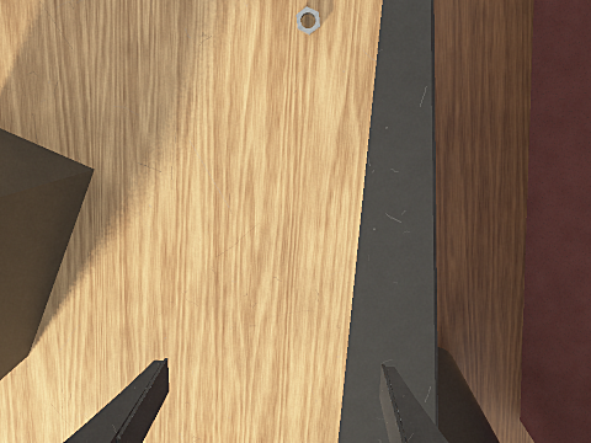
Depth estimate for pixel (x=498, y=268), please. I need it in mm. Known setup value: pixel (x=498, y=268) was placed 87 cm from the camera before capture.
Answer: The camera is 870 millimeters from pixel (x=498, y=268).
